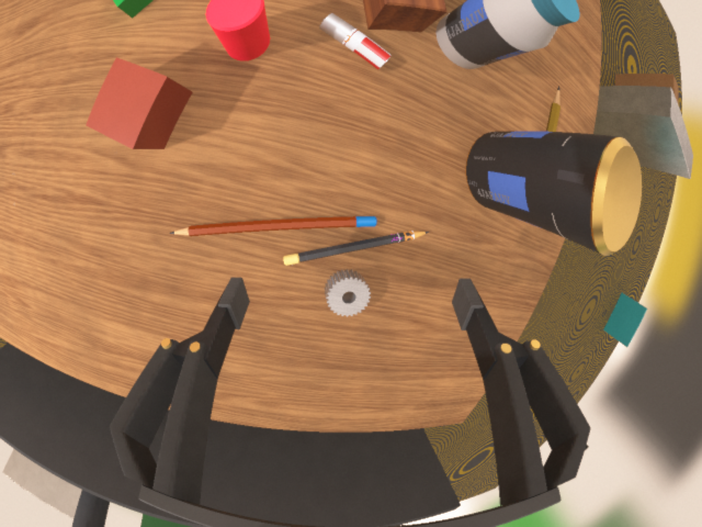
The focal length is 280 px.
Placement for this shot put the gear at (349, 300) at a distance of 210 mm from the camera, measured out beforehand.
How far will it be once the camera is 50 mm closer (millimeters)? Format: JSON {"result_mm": 160}
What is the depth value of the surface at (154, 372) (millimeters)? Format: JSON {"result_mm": 83}
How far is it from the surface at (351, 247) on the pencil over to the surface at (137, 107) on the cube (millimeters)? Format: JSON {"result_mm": 169}
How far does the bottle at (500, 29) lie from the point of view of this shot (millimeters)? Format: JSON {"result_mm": 102}
